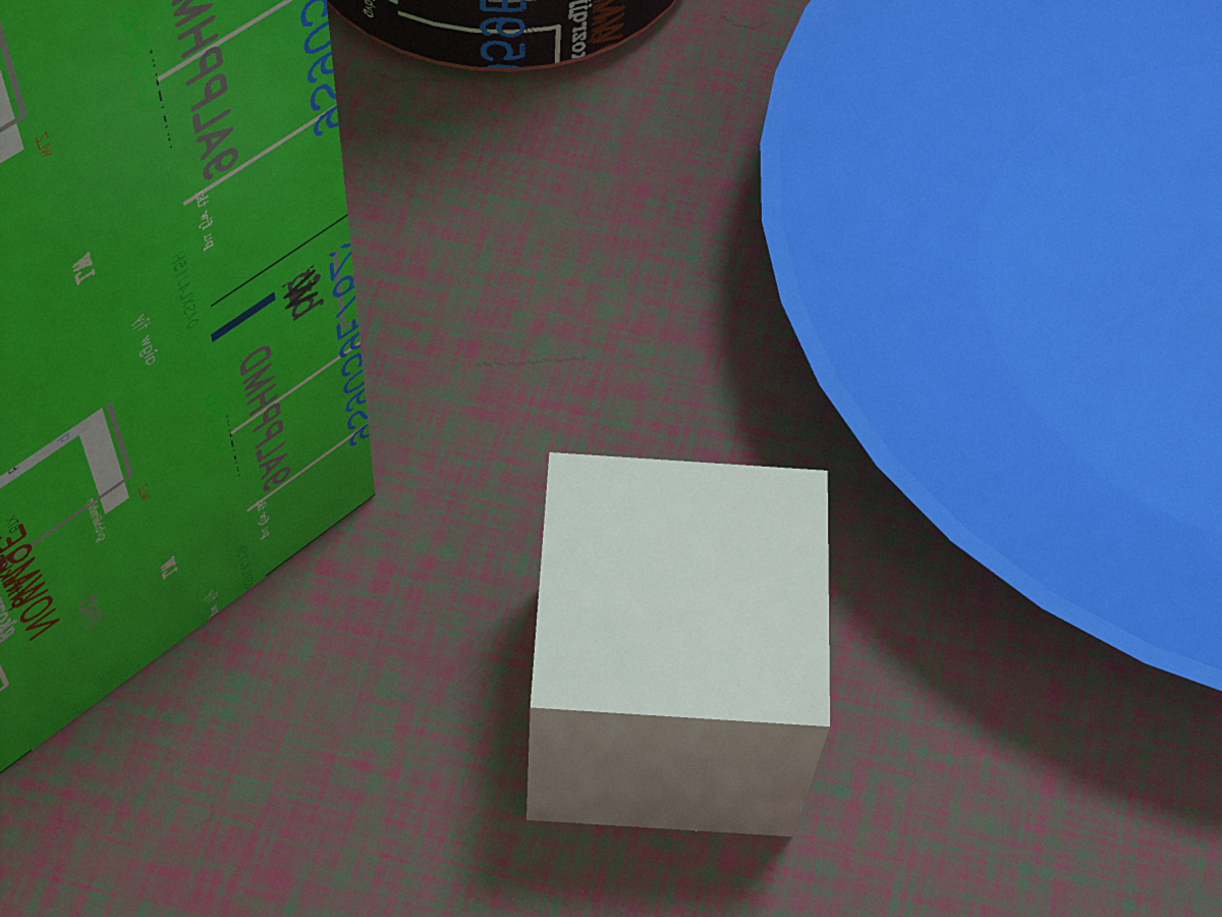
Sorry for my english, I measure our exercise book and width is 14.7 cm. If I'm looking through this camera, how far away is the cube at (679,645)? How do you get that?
True size ≈ 3.7 cm
Endpoints: (535, 636), (828, 654)
Size in pixels = √((828 − 535)² + (654 − 636)²) = 294 px
Focal length ≈ 2030 px
Distance = focal length × true size ÷ size in pixels = 2030 × 3.7 ÷ 294 = 25.5 cm
